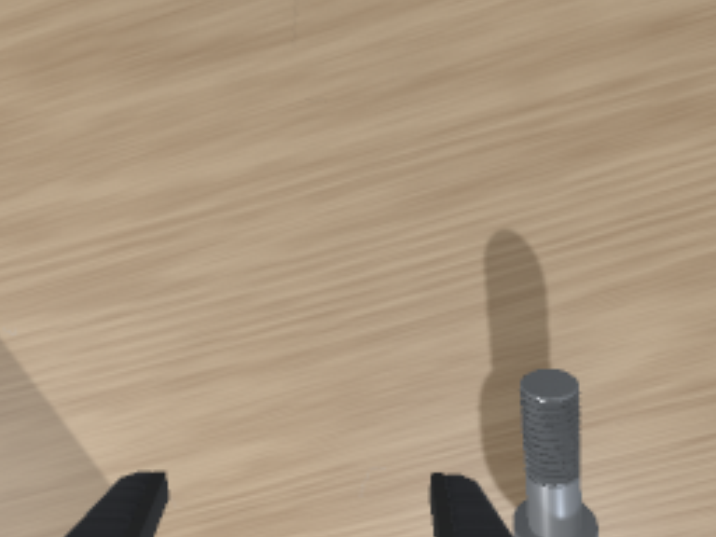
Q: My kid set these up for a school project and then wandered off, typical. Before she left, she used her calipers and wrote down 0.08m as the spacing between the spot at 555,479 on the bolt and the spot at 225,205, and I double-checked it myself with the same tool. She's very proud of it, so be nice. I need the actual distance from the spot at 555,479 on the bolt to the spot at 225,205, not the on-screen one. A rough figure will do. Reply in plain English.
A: 0.08m
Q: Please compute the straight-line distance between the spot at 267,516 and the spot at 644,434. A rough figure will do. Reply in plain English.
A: Straight line: 0.08m.
